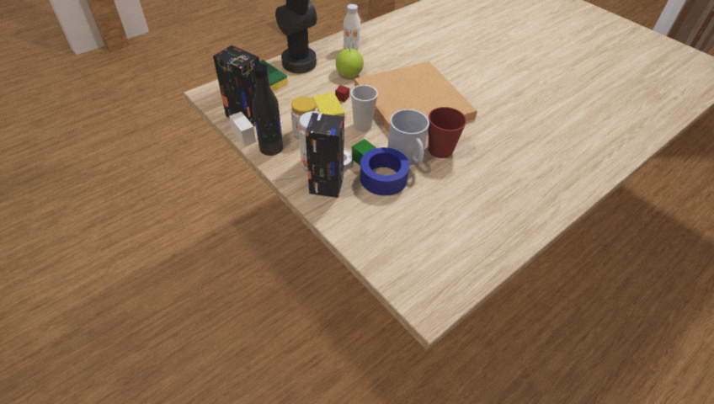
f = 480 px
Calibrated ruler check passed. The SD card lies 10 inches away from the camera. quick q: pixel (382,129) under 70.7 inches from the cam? yes
